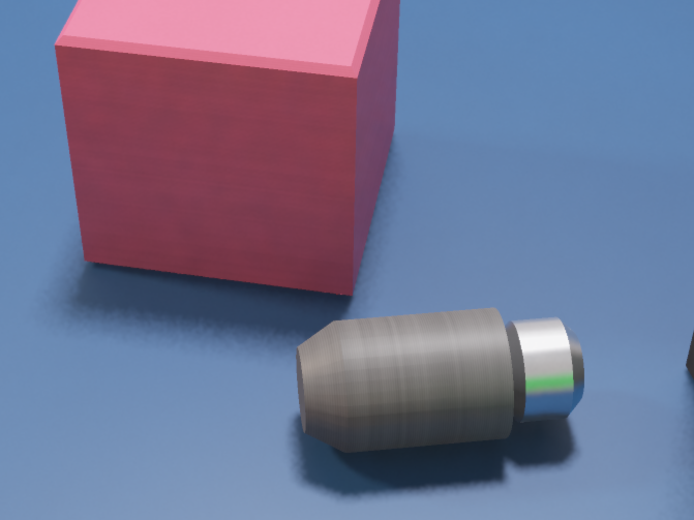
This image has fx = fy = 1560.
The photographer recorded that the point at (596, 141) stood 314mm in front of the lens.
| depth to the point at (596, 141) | 314mm |
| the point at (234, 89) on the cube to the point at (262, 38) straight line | 9mm |
